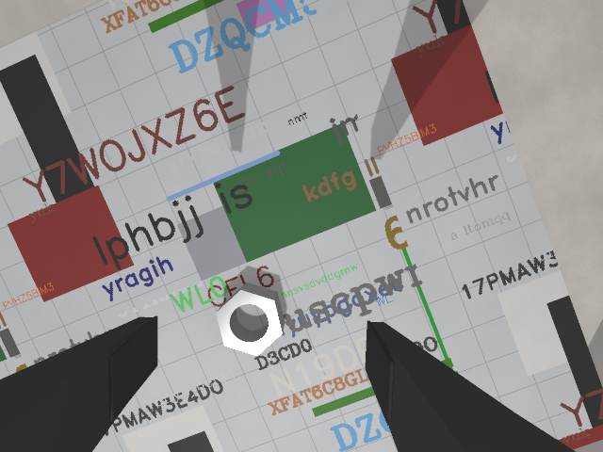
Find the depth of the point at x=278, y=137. Approximately 250 mm.
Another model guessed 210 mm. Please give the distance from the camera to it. It's 250 mm away.
